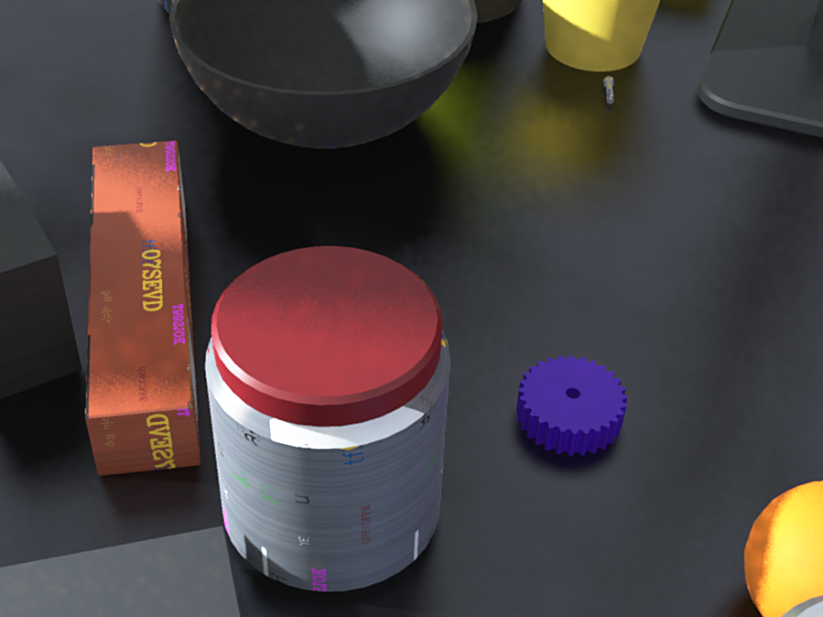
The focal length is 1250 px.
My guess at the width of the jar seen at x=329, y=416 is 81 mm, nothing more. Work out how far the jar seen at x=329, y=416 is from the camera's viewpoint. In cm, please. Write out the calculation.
Real size ≈ 8.5 cm
Endpoints: (210, 410), (445, 426)
Size in the image = √((445 - 210)² + (426 - 410)²) = 236 px
Depth = focal length · real size / size in the image = 1250 · 8.5 / 236 = 45.0 cm
